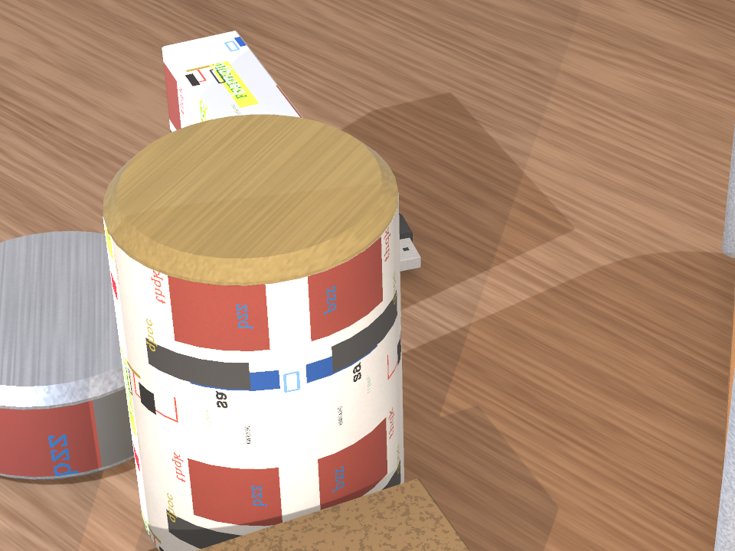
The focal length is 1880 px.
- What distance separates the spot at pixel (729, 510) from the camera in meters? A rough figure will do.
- Approximately 0.32 m.
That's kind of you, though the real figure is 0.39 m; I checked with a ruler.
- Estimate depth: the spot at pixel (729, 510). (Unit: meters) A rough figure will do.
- 0.39 m.
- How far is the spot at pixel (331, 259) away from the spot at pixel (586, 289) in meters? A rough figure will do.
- Approximately 0.23 m.
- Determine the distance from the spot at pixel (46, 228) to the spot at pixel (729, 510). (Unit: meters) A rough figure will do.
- Approximately 0.47 m.
